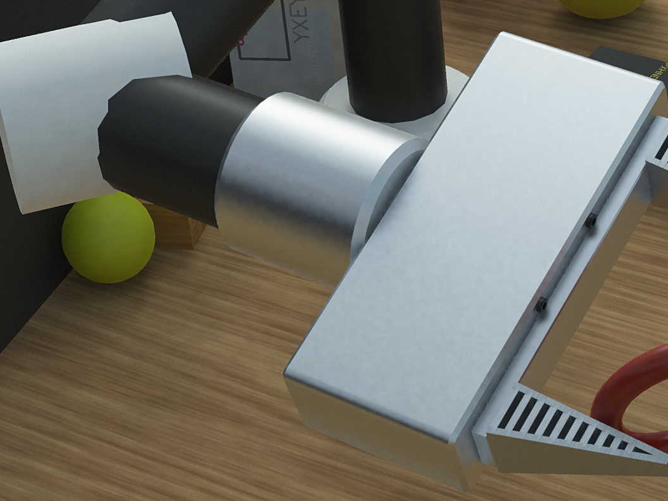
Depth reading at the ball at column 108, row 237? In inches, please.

~40.4 inches

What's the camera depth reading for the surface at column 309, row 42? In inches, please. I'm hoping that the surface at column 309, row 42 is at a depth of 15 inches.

~45.3 inches

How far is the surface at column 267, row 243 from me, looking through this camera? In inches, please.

~29.7 inches

